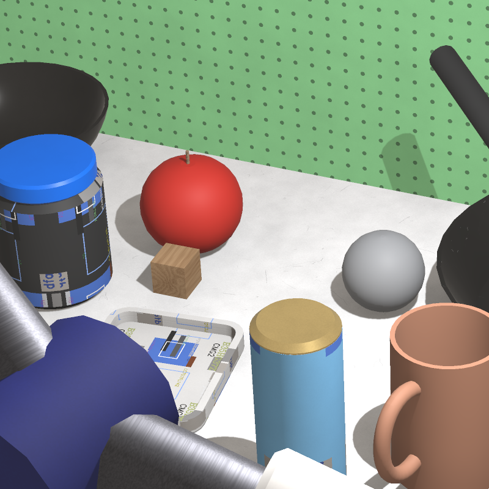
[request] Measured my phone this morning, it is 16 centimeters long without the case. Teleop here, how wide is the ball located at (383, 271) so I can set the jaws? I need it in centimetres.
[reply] about 6 centimeters
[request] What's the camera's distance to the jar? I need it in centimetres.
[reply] about 130 centimeters
